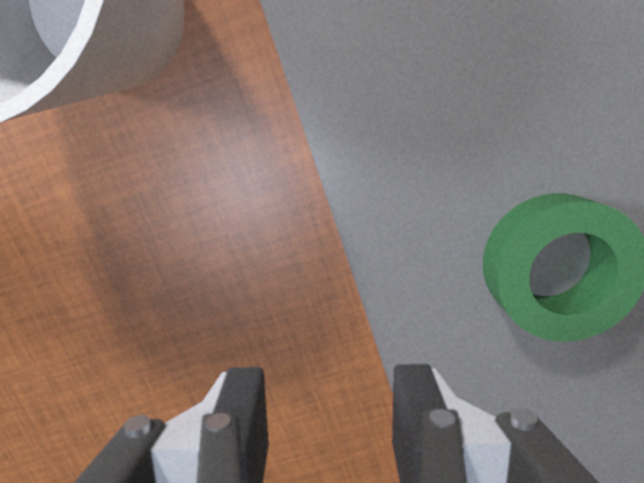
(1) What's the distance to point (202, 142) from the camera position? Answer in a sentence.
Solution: It's about 17.9 cm away.
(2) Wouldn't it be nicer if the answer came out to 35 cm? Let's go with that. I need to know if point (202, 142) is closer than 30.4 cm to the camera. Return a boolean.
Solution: true
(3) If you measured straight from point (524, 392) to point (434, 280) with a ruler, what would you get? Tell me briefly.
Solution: Roughly 6.8 cm.
